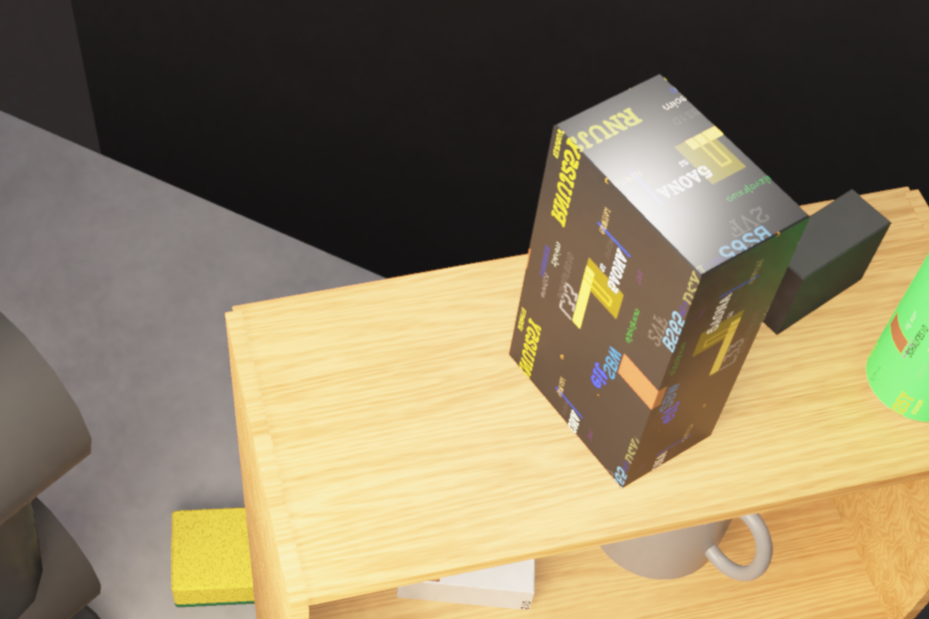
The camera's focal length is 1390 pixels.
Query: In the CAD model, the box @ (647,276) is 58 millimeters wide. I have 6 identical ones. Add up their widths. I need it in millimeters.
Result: 348 millimeters
